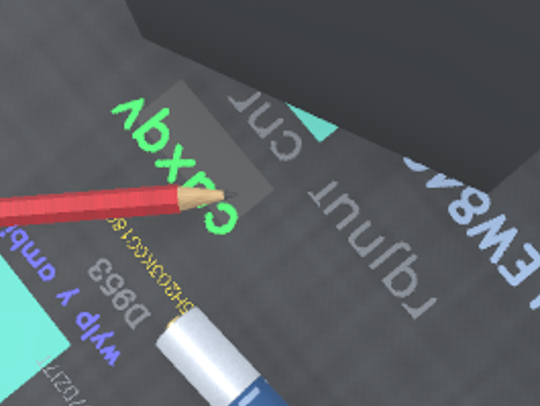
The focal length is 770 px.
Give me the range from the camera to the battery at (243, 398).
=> 7.3 inches
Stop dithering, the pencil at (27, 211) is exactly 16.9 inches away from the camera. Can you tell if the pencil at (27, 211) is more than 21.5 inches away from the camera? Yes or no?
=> no
